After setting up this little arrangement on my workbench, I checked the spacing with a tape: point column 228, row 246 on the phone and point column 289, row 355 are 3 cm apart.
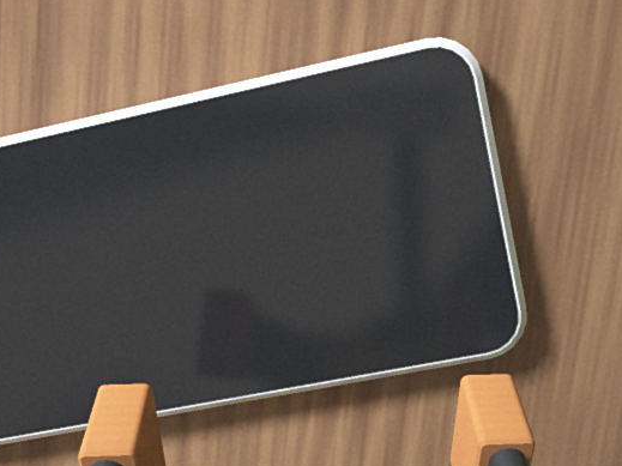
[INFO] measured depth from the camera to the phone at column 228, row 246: 17.4 cm
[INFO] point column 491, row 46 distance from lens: 16.8 cm
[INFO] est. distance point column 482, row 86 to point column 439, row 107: 1.1 cm
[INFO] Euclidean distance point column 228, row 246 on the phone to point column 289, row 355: 3 cm
